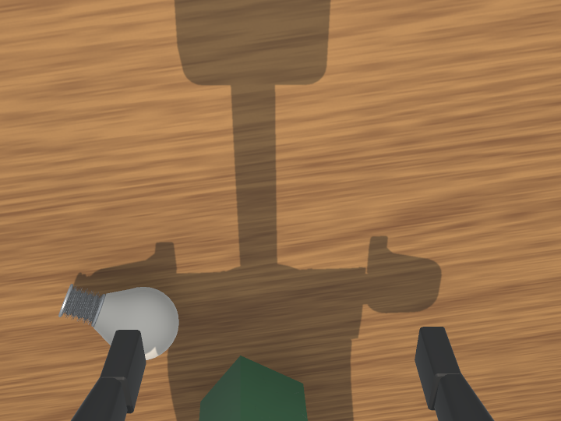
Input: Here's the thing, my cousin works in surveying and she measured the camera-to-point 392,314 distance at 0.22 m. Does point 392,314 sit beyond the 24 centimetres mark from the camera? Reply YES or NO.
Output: NO
